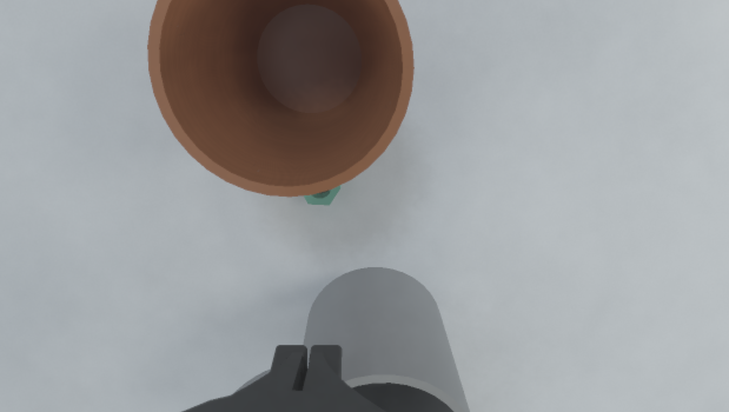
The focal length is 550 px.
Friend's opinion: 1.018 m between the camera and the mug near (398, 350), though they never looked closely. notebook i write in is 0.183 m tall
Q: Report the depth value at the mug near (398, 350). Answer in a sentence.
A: Relative to the camera, the mug near (398, 350) sits at a depth of 0.188 m.
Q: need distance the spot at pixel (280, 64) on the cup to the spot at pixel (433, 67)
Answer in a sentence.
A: A straight line from the spot at pixel (280, 64) on the cup to the spot at pixel (433, 67) would be 0.063 m long.
